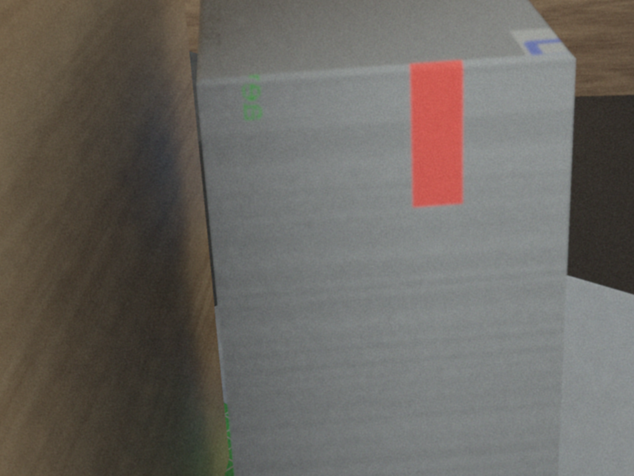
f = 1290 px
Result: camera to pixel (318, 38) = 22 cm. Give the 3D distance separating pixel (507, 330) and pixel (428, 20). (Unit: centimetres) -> 5.6 cm.
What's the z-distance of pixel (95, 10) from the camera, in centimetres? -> 30 cm.
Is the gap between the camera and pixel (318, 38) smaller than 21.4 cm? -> Nope.
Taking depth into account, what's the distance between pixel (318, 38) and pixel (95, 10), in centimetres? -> 9.7 cm.
